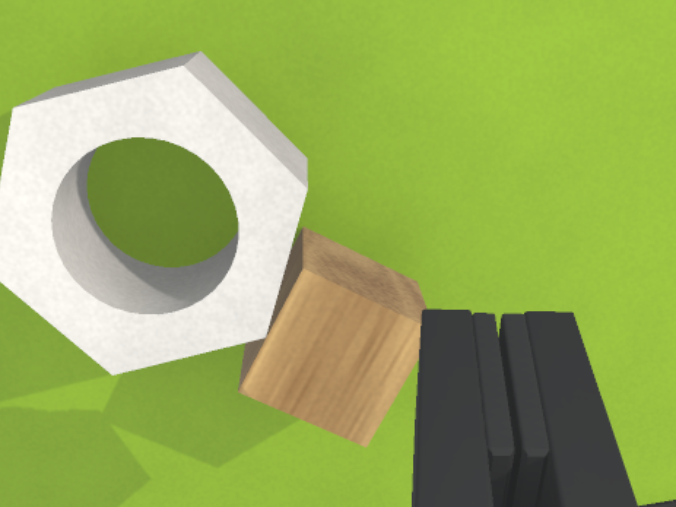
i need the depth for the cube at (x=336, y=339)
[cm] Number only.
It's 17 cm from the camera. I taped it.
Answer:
17
